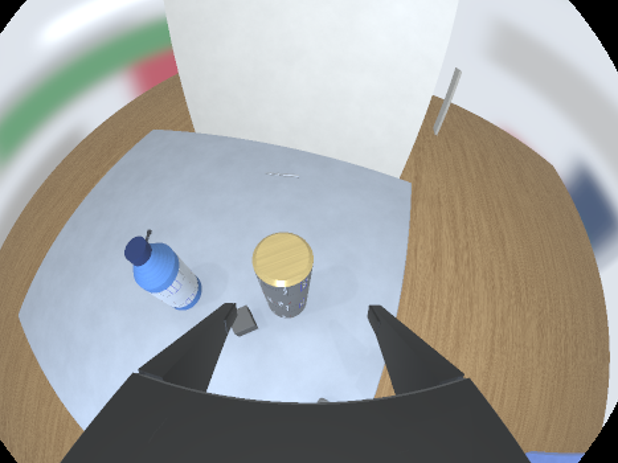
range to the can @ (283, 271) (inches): 7
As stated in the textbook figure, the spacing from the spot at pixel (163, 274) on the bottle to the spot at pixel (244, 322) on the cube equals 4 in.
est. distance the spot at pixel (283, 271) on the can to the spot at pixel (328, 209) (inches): 8
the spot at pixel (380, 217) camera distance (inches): 14
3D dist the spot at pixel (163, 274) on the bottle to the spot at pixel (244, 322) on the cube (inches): 4
